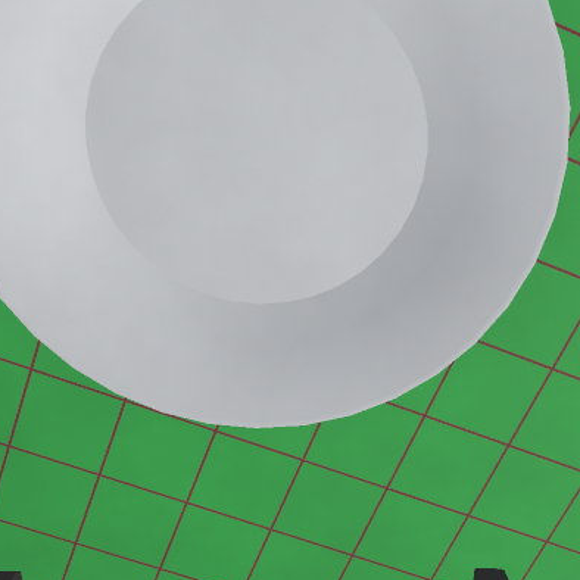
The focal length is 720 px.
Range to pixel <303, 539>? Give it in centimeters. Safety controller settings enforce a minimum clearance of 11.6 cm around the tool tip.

Depth: 38.1 centimetres.

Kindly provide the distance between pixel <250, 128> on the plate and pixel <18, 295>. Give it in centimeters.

I get 12 centimetres.

